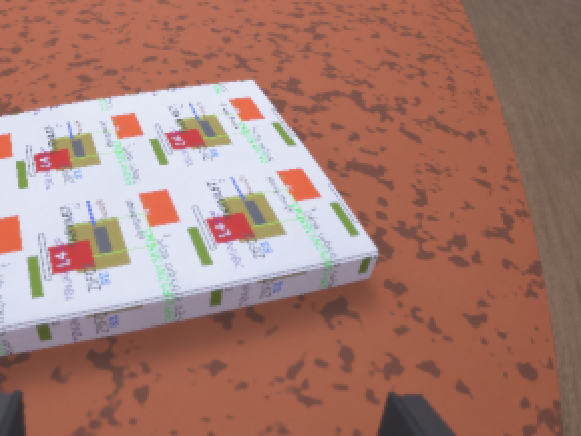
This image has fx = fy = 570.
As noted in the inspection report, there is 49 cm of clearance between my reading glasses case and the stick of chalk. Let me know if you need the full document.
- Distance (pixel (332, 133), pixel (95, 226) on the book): 14.5 cm
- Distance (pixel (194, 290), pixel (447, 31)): 35.5 cm
